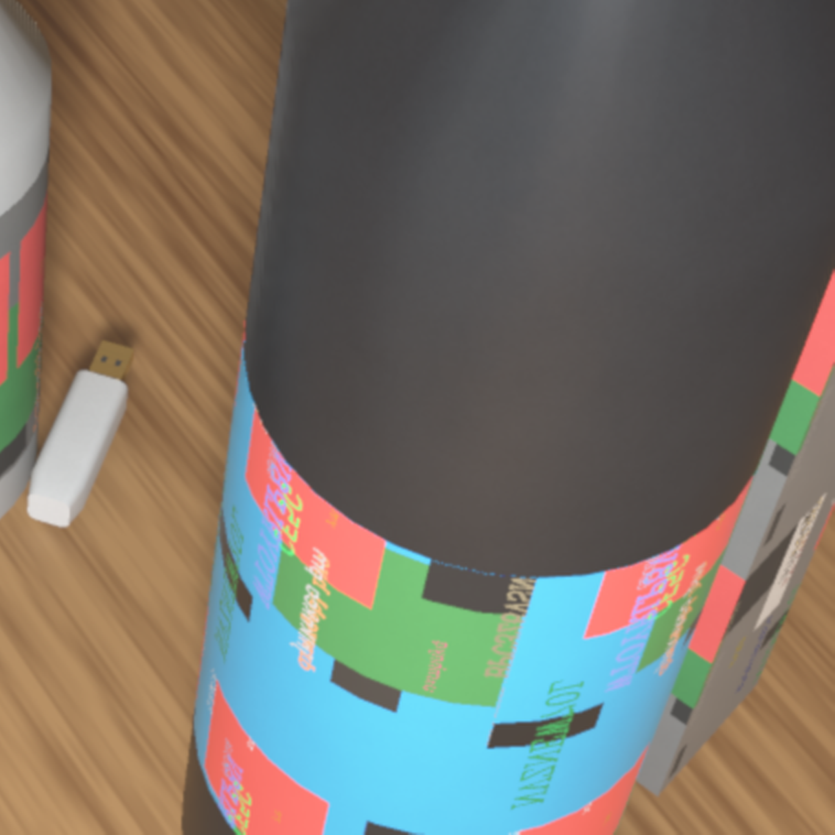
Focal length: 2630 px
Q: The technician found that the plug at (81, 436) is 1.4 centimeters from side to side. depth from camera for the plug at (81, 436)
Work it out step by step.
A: Physical size = 1.4 cm (from the question)
Opposite edges: (56, 421), (109, 444)
Apparent size = √((109 - 56)² + (444 - 421)²) = 58 px
Depth = focal length · physical size / apparent size = 2630 · 1.4 / 58 = 63.5 cm
